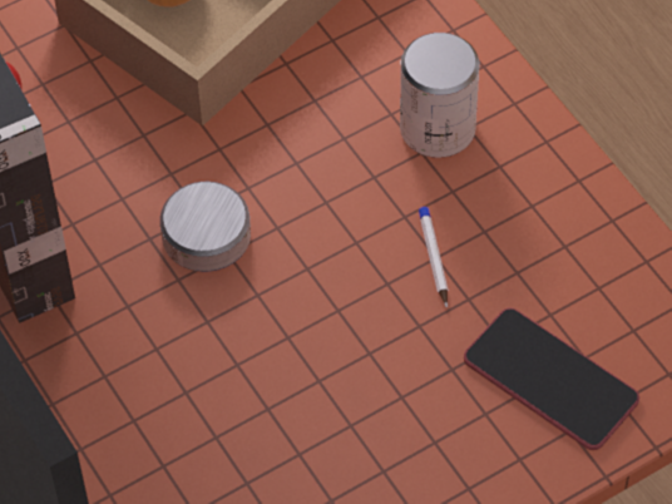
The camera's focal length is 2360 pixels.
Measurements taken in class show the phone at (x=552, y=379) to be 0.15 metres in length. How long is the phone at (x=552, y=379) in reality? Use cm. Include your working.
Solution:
Real size ≈ 15.0 cm (from the question)
So the length is 15.0 cm.
